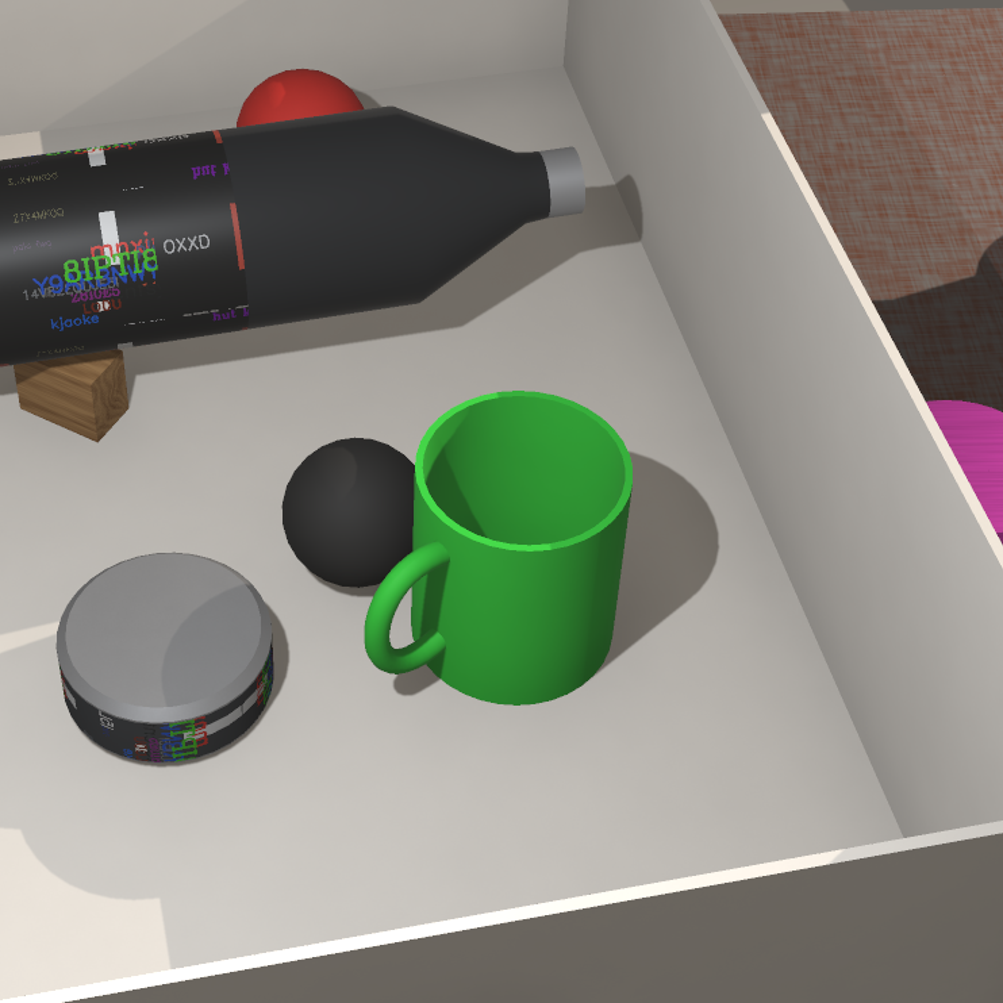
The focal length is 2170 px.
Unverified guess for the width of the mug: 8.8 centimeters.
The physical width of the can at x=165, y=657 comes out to 8.3 centimeters.
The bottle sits 90.5 centimeters from the camera.
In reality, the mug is 8.4 centimeters wide.
